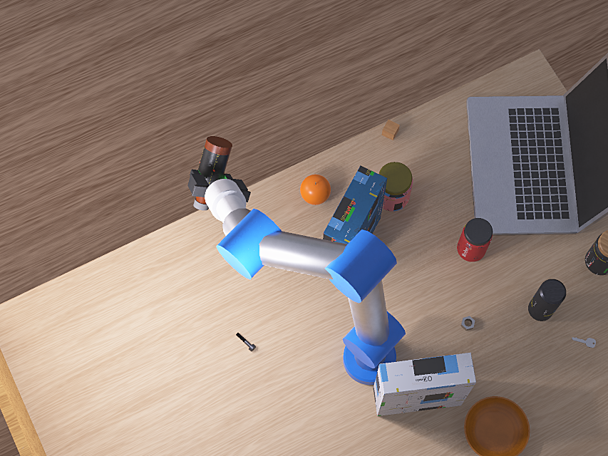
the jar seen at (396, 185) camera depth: 8 ft
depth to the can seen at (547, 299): 7 ft
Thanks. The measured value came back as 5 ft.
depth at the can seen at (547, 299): 5 ft
